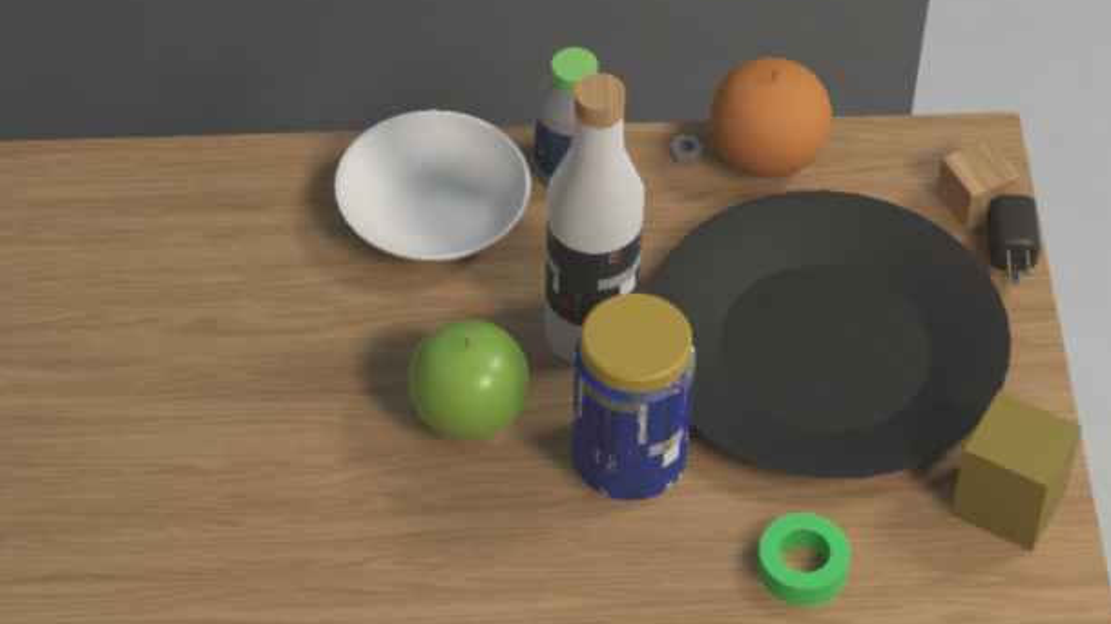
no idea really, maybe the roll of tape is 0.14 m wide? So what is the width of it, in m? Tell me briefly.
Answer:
0.06 m
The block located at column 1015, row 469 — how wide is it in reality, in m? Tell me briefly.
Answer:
0.07 m, roughly.
